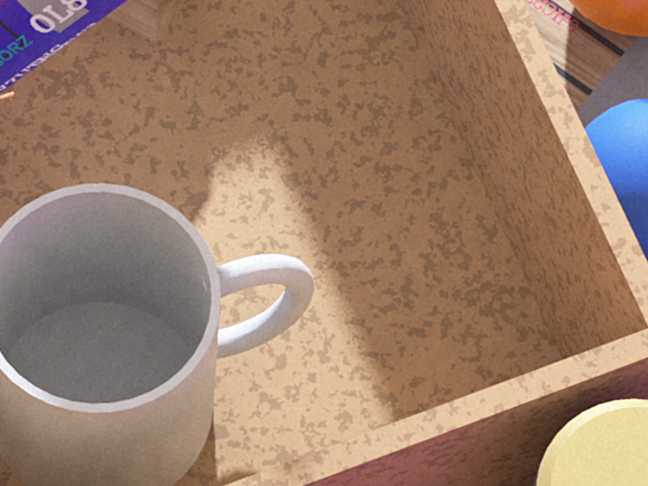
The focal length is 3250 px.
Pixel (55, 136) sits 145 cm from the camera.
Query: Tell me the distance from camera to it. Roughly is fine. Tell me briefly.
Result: The distance between the lens and pixel (55, 136) is 145 cm.
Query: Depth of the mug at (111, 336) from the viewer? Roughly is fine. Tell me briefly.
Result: Along the camera's viewing axis, the mug at (111, 336) is 141 cm out.
